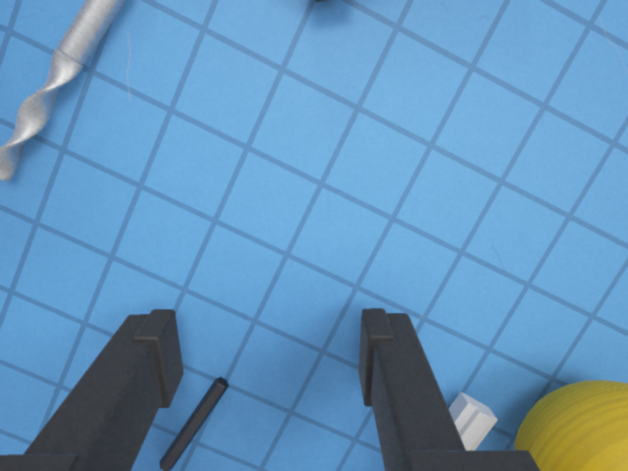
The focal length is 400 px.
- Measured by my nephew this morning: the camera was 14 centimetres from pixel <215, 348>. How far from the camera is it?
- 14 centimetres
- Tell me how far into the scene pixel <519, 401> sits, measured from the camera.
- about 14.5 centimetres
